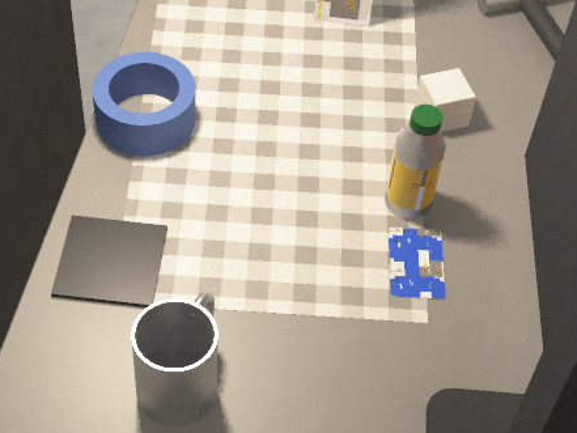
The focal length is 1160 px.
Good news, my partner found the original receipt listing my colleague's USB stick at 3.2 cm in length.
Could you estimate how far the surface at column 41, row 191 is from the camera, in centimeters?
211.4 cm
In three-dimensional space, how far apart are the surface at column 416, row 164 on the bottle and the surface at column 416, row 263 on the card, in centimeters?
10.3 cm
